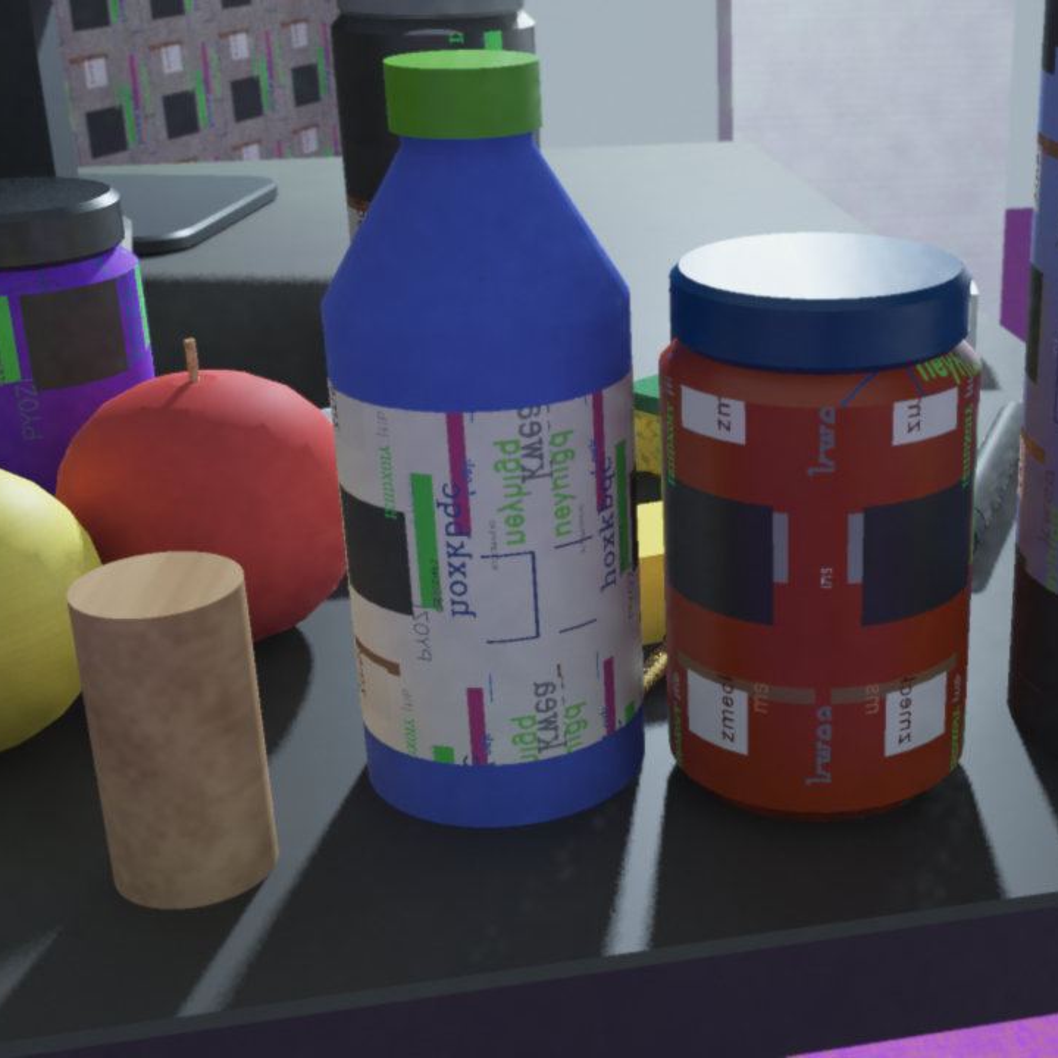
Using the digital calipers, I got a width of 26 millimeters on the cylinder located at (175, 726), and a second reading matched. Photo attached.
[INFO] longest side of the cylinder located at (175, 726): 58 millimeters
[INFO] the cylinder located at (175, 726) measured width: 26 millimeters
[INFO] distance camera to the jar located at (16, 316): 370 millimeters
